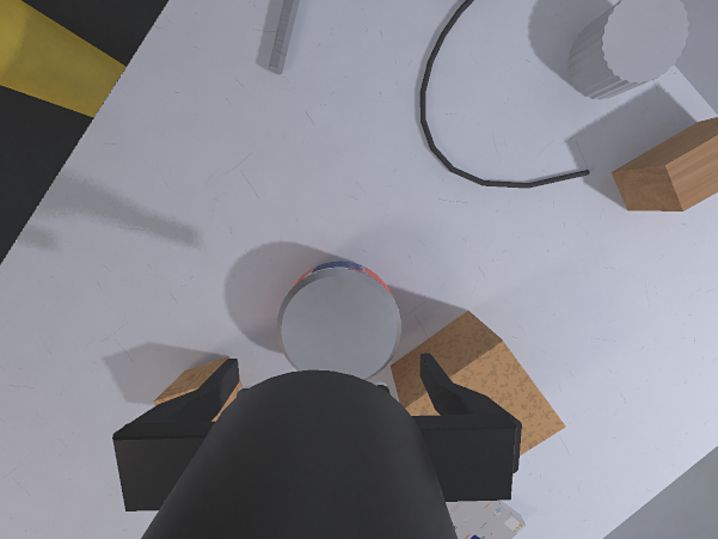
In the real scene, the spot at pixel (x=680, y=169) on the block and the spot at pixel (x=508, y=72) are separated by 4.7 inches, point to point.
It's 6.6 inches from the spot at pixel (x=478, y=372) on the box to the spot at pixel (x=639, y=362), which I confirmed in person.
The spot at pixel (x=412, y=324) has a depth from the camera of 9.2 inches.
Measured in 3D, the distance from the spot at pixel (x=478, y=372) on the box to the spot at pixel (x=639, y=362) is 6.6 inches.
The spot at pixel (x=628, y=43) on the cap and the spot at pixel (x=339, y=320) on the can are 9.4 inches apart.
